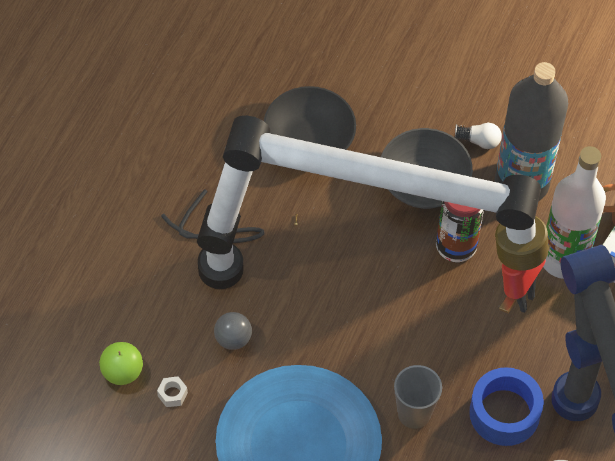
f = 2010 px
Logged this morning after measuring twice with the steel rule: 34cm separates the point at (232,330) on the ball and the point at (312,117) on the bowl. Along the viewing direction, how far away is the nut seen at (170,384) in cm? 236
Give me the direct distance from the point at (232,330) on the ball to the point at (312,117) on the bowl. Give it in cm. 34
